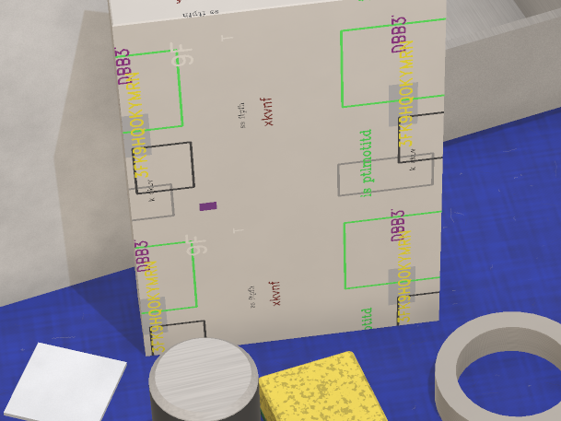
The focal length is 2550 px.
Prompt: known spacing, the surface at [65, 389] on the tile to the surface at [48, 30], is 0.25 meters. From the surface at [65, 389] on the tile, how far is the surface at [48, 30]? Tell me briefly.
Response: From what you told me, 0.25 meters.

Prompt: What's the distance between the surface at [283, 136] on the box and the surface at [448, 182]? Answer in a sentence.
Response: It comes to 0.26 meters.

